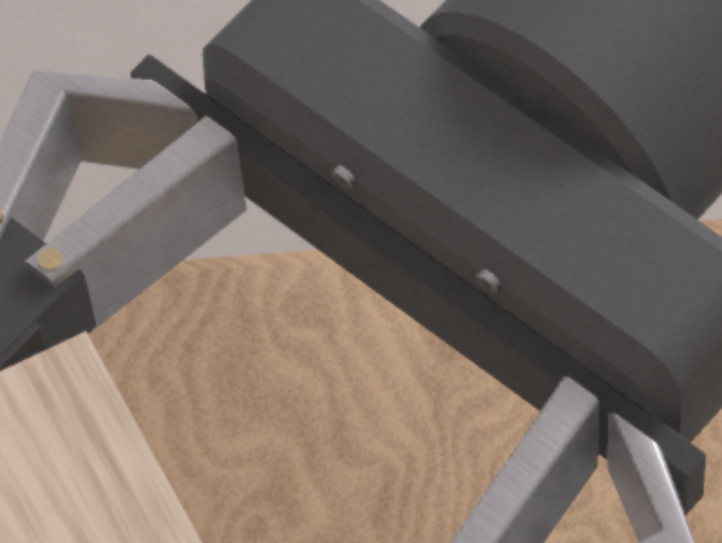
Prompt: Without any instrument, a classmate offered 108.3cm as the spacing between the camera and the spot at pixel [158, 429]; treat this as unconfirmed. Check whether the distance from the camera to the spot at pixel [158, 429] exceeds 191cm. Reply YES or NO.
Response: NO

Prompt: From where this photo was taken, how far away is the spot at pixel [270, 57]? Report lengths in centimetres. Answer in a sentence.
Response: The spot at pixel [270, 57] sits about 69cm away.

